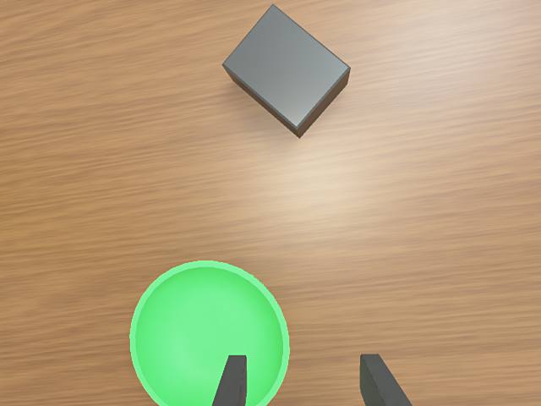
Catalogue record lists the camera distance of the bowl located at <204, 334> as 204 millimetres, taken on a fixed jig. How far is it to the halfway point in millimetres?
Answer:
102 millimetres
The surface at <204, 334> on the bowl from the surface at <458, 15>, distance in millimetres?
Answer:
approx. 217 millimetres
